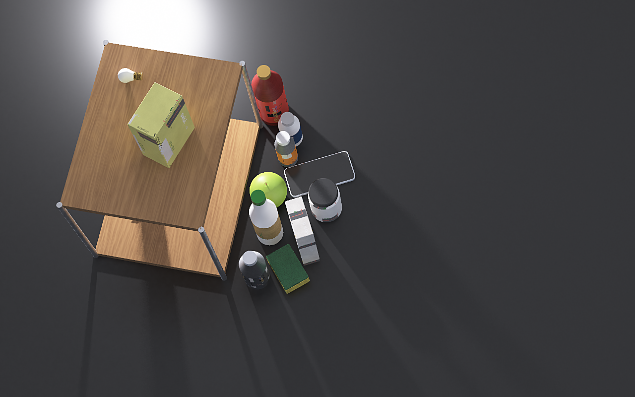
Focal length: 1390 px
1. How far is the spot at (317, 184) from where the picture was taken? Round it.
approximately 10 feet
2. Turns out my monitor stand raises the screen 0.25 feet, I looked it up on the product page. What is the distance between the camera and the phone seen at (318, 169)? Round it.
approximately 10 feet
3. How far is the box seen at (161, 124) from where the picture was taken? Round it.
approximately 9 feet
